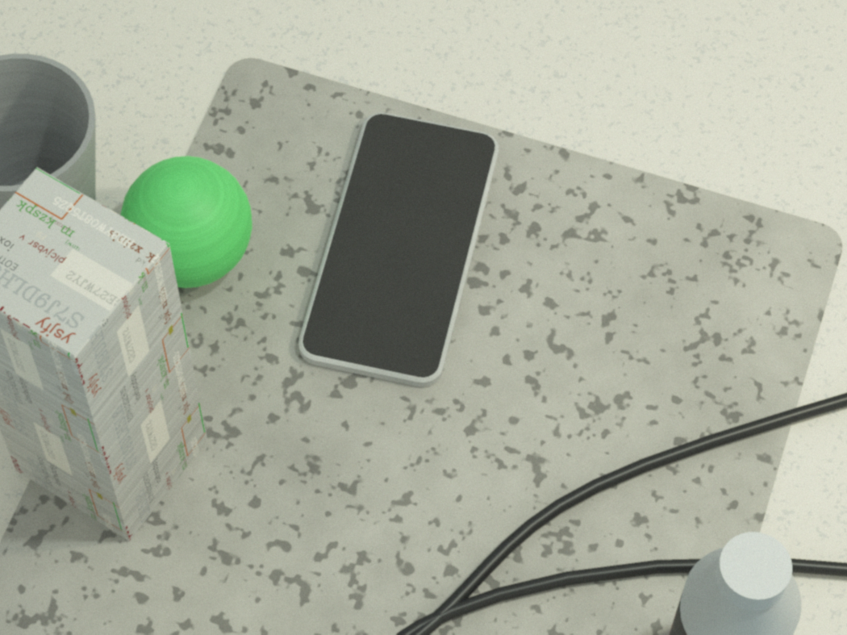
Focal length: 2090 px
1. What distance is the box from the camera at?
84.9 centimetres
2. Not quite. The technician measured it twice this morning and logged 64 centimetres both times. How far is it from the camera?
64 centimetres
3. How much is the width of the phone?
5.7 centimetres
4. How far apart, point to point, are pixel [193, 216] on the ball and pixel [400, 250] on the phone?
8.8 centimetres
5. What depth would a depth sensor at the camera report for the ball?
77.7 centimetres
